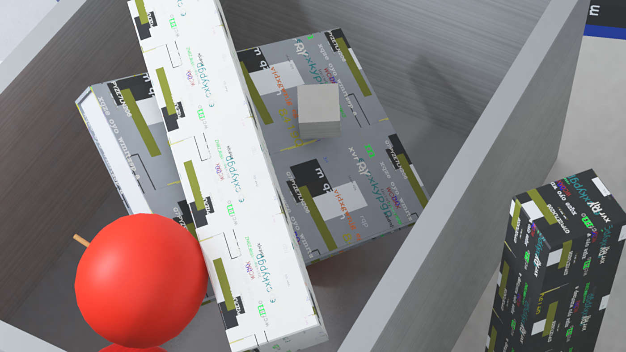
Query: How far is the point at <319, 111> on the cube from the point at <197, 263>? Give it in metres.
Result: 0.148
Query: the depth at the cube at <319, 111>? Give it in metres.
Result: 0.806
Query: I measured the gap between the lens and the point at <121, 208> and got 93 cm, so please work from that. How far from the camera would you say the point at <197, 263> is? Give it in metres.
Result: 0.697
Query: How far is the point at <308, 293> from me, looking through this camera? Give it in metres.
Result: 0.691
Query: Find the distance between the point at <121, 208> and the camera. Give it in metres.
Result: 0.93
